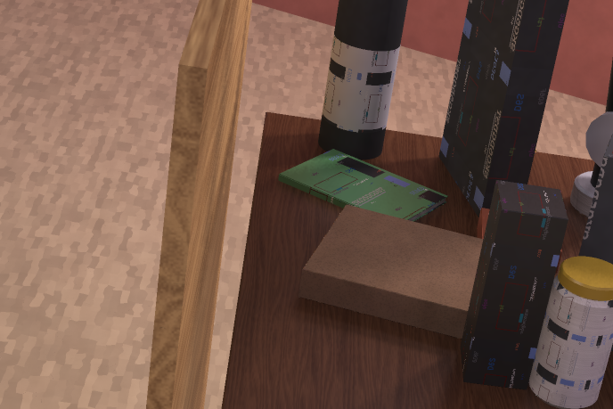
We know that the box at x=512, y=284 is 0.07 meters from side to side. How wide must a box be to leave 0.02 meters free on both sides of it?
Going by the figure you gave, it's 0.11 meters.
